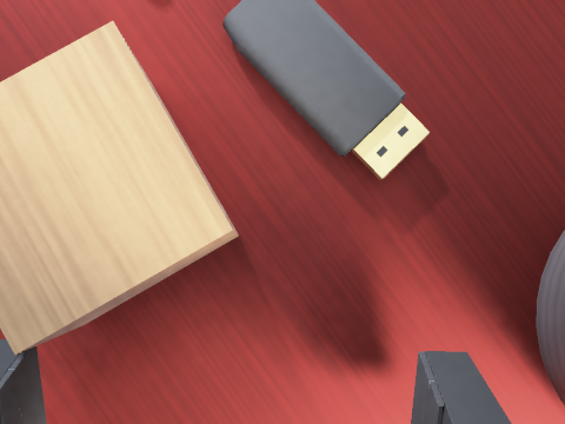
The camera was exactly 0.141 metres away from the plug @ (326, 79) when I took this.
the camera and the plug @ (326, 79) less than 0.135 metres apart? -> No
